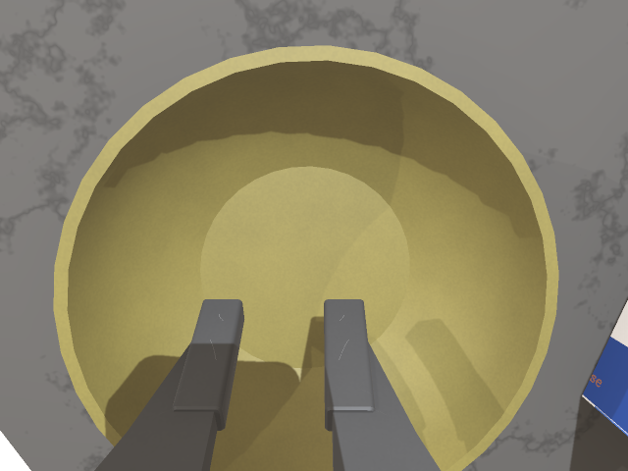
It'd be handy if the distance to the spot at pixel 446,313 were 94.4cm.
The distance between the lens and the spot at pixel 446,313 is 14.5cm.
